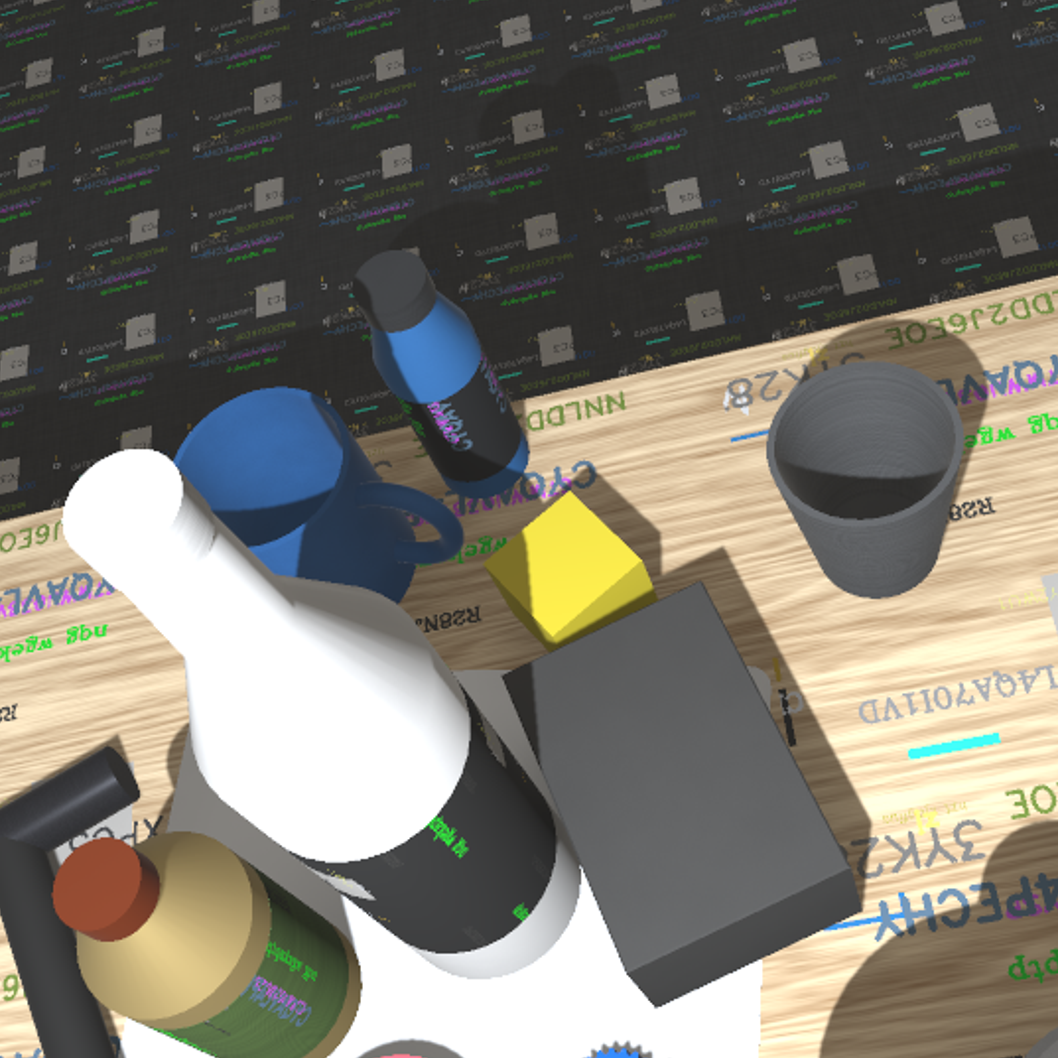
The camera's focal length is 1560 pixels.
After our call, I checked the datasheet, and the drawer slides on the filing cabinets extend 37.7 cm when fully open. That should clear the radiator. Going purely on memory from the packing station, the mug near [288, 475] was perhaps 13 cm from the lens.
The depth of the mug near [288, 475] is 70.1 cm.
